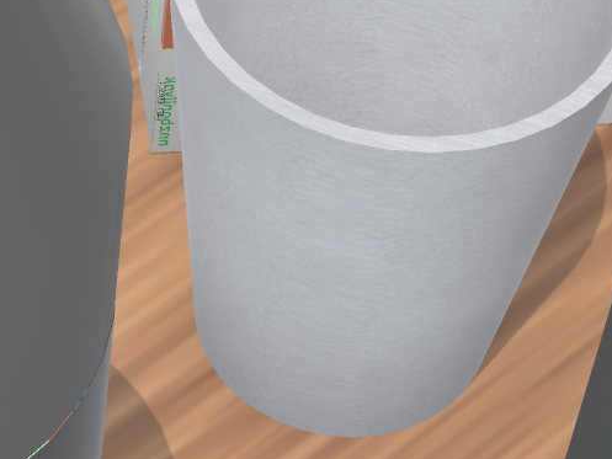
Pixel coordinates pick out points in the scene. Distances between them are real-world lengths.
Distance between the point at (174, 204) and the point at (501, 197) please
10.4 cm
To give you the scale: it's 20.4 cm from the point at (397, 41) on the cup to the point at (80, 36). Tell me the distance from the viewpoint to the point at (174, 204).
56.2 cm
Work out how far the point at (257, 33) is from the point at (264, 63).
0.7 cm
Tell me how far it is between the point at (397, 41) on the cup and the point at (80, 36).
20.4 cm
